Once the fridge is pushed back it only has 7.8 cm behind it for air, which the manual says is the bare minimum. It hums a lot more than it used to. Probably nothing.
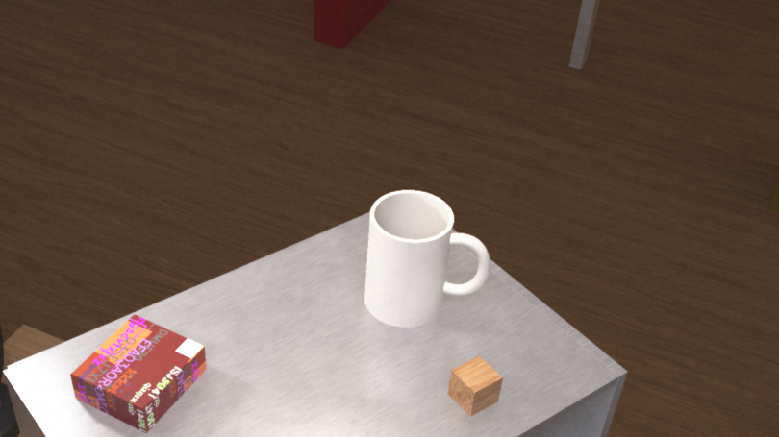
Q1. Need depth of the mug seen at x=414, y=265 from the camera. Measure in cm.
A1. Approx. 87.7 cm.

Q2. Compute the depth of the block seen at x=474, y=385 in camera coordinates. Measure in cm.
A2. Approx. 83.9 cm.

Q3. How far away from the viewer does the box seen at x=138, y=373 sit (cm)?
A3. Approx. 83.7 cm.

